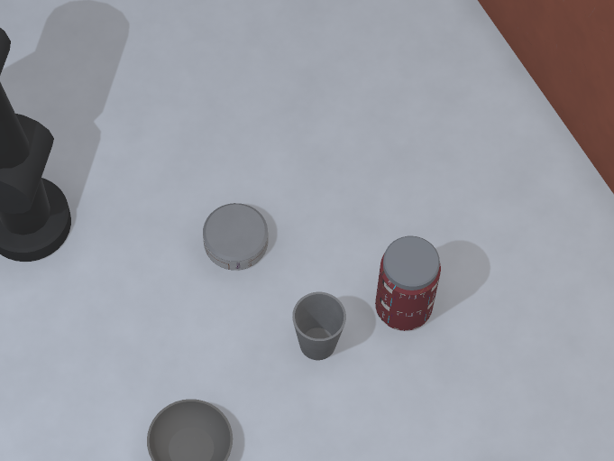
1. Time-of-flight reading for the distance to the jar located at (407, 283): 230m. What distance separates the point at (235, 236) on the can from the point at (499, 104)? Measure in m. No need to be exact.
0.4m.
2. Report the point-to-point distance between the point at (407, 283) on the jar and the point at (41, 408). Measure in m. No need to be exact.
0.5m.
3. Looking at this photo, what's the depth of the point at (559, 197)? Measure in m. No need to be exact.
2.1m.
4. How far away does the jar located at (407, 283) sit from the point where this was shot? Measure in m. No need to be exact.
I think there's been a mix-up: it looks like 1.8m, not 230m.
